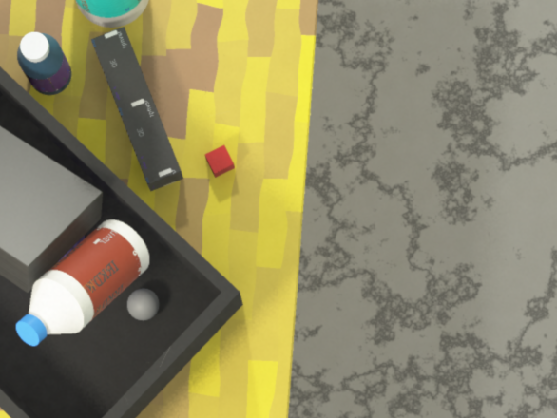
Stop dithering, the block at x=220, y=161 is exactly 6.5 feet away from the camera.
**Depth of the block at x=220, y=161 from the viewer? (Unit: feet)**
6.5 feet

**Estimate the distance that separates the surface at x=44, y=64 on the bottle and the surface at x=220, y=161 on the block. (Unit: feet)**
~0.7 feet

